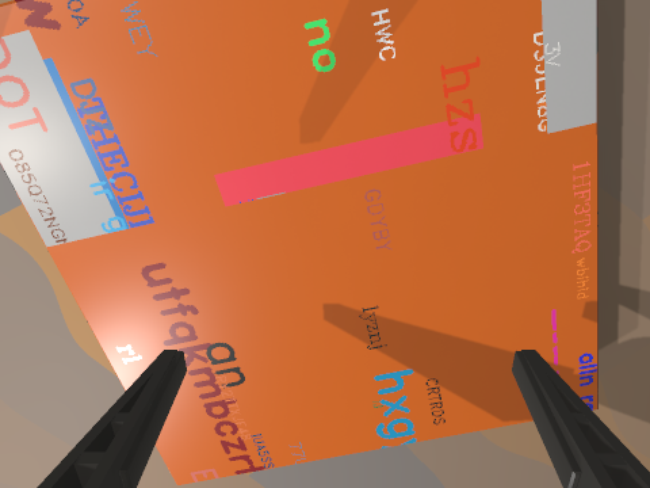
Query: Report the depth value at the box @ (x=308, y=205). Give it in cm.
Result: around 15.8 centimetres
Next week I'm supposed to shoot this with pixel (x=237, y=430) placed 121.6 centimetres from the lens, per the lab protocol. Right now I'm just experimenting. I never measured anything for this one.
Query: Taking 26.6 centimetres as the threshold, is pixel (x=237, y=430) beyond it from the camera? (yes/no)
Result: no
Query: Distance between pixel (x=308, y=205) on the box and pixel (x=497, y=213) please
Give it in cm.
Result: around 6.2 centimetres
